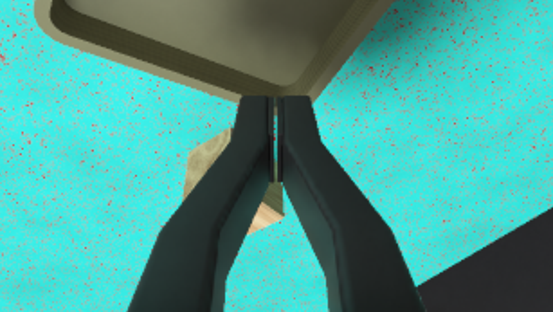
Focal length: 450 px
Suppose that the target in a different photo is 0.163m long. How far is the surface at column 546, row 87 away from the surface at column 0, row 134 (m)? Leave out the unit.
0.317

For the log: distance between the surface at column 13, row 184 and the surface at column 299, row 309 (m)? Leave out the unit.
0.296

